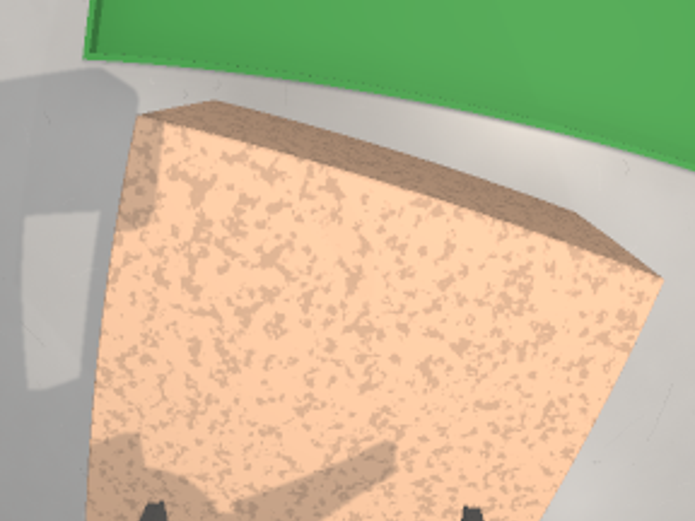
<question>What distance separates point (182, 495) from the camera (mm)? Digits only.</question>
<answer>206</answer>
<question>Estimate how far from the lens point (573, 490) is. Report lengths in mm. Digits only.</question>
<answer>314</answer>
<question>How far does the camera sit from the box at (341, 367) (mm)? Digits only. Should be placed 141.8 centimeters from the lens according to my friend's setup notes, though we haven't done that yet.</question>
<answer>188</answer>
